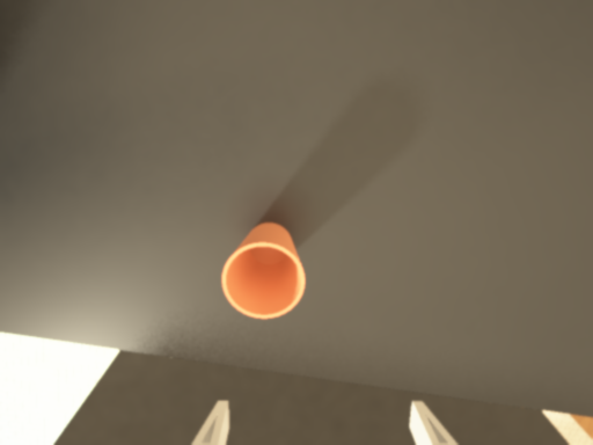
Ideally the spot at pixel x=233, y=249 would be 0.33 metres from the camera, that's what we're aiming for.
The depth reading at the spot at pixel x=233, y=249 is 0.443 metres.
